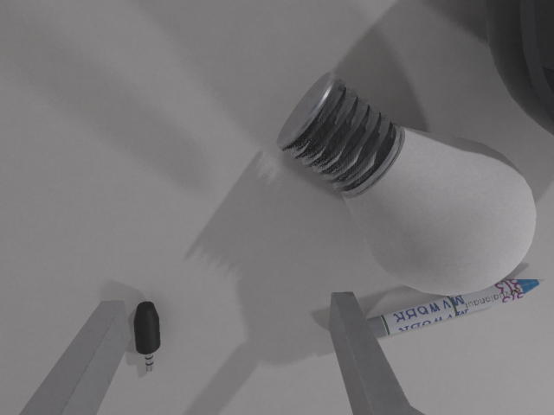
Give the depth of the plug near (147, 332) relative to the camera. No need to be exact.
14 cm
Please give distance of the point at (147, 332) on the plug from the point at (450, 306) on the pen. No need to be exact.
13 cm
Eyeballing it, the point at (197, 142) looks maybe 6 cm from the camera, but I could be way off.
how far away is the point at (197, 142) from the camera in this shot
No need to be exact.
12 cm
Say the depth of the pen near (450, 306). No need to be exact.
15 cm
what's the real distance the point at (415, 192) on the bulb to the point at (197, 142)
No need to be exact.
7 cm
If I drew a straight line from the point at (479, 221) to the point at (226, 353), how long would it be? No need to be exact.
12 cm
